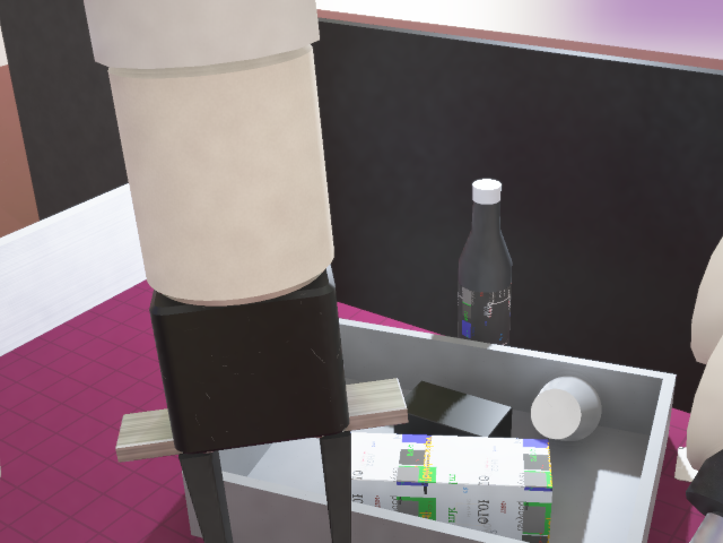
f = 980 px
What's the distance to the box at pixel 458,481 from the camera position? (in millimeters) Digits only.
869
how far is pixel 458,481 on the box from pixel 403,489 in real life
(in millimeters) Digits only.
49
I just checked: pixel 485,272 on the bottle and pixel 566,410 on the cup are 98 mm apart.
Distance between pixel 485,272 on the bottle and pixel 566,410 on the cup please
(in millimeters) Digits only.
98
